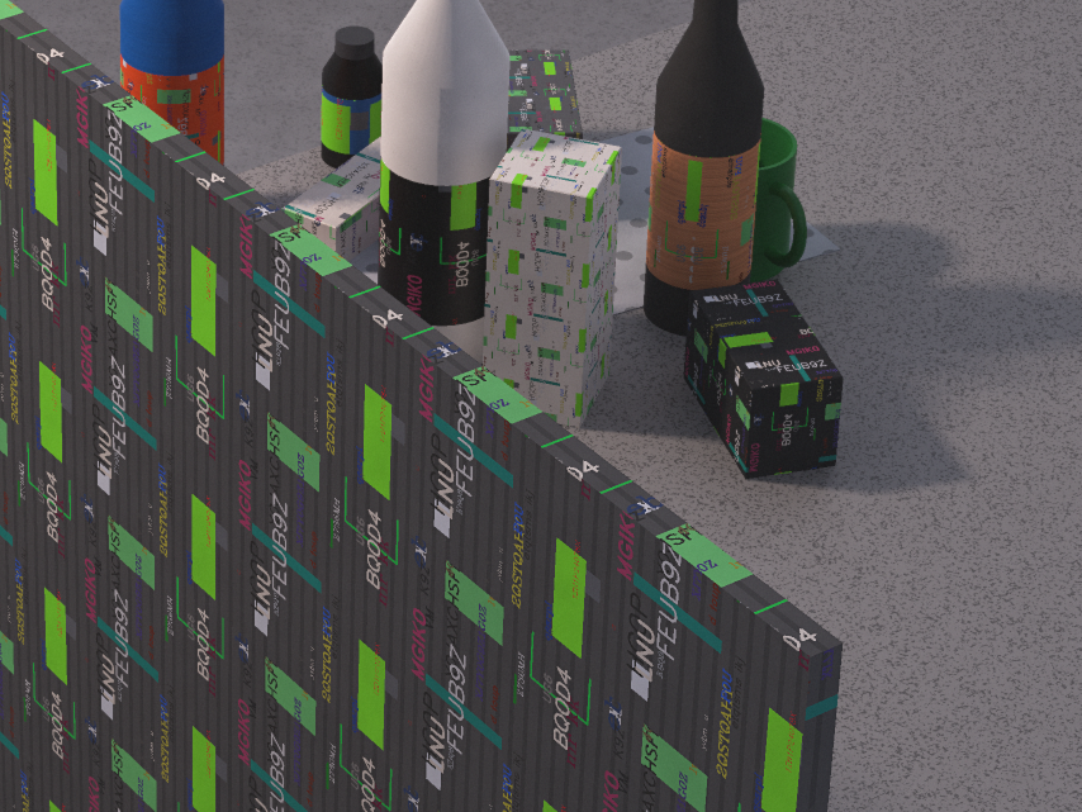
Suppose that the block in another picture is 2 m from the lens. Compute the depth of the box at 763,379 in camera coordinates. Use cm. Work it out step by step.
Physical size ~ 15.1 cm
Endpoints: (709, 289), (818, 468)
Size in the image = sqrt((818 - 709)**2 + (468 - 289)**2) = 210 px
Focal length ~ 4480 px
Distance from the camera = focal length * physical size / size in the image = 4480 * 15.1 / 210 = 322.1 cm
